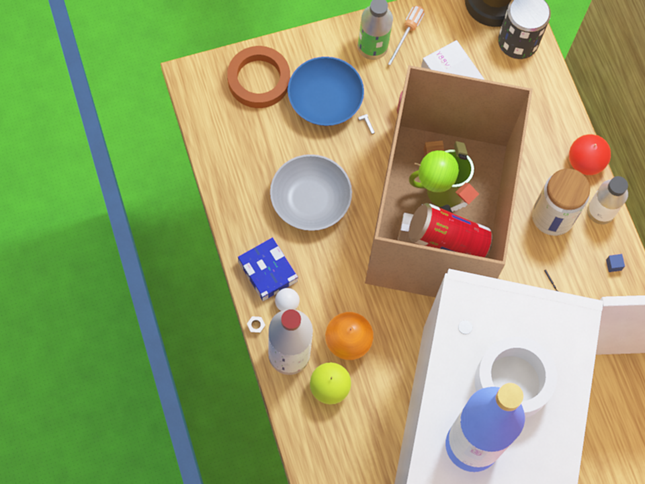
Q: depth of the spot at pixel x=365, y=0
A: 3.07 metres
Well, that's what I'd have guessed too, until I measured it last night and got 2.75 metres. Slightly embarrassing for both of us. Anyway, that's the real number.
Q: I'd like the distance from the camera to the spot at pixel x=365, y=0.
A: 2.75 metres
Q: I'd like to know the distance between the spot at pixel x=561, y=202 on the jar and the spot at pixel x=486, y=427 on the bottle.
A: 0.54 metres
